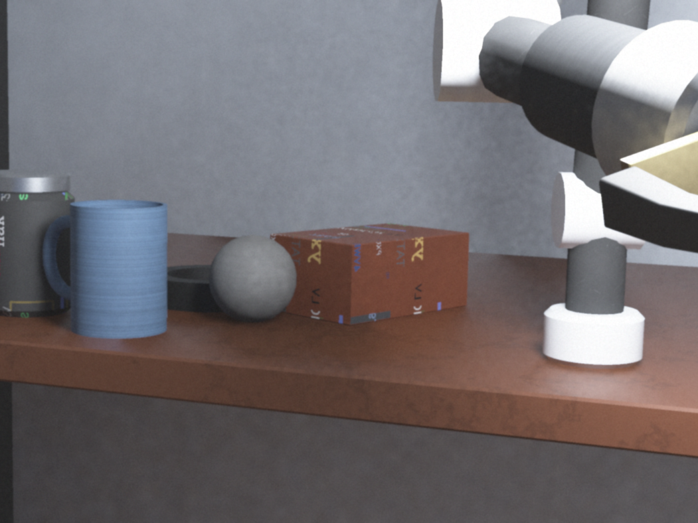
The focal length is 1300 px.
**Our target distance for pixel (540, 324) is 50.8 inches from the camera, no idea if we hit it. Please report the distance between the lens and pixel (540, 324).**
about 40.7 inches

